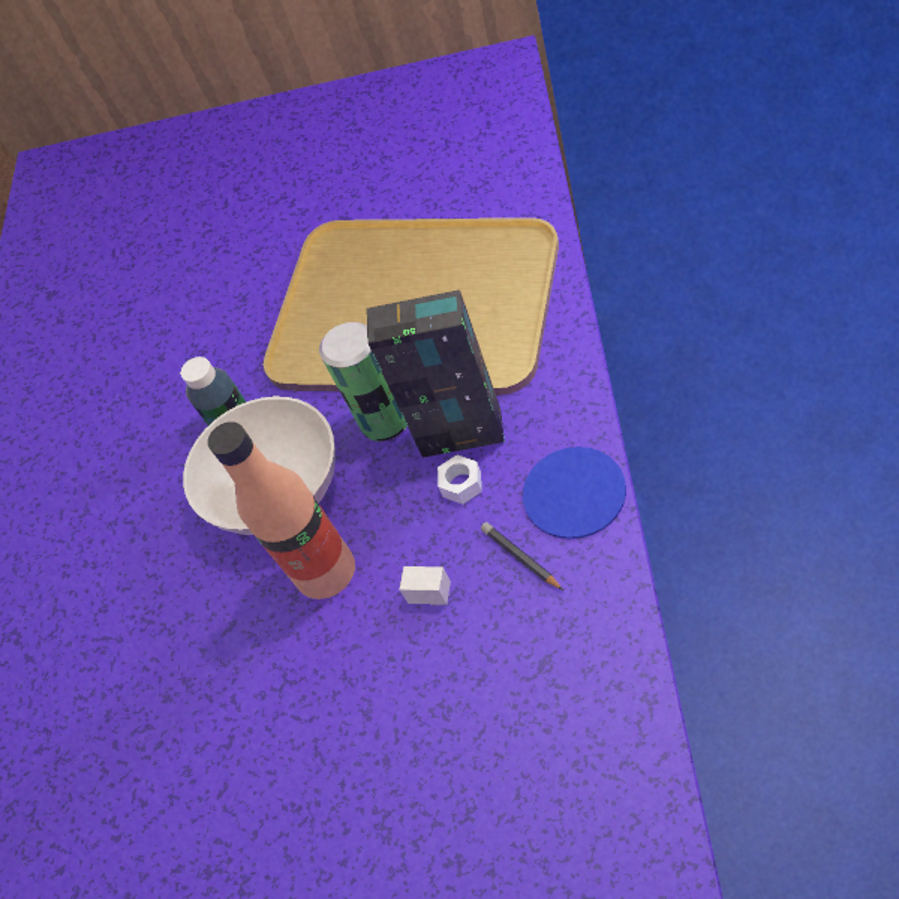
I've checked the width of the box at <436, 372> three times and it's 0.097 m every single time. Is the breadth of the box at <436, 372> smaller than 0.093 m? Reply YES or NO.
NO
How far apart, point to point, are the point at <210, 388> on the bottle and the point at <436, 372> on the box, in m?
0.275 m
